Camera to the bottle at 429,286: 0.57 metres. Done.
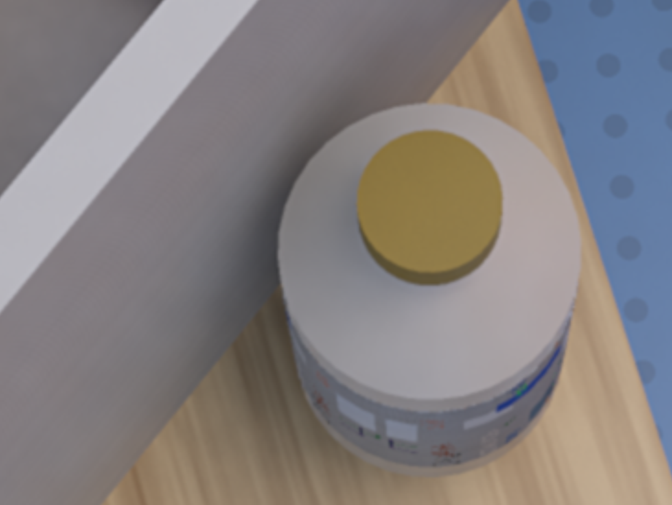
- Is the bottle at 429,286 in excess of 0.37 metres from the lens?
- Yes
